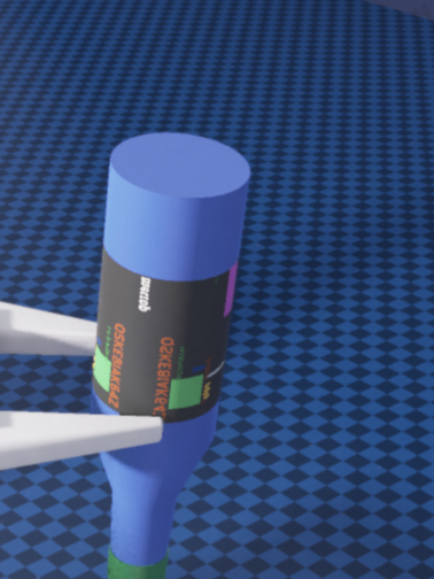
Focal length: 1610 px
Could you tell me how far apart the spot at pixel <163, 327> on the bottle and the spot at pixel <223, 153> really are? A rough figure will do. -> Around 8 centimetres
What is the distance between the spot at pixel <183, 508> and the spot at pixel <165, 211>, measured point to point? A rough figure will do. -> Around 169 centimetres
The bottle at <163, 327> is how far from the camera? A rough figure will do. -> Around 70 centimetres
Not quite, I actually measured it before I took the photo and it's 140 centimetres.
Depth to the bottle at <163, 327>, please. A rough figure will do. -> 140 centimetres
